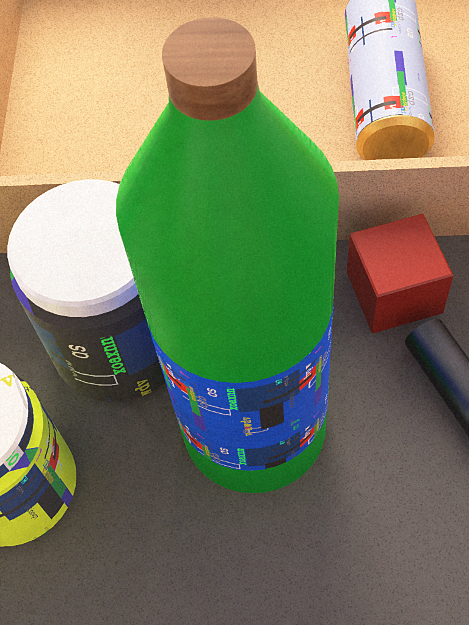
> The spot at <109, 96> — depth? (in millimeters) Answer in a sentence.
The depth is 698 millimeters.
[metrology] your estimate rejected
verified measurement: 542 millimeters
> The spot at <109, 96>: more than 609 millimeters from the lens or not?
No.
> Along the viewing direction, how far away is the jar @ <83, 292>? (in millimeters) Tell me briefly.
Depth: 368 millimeters.
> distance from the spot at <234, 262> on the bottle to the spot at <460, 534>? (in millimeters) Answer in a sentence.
I get 211 millimeters.
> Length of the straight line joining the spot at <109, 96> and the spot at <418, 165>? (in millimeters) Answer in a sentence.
It comes to 203 millimeters.
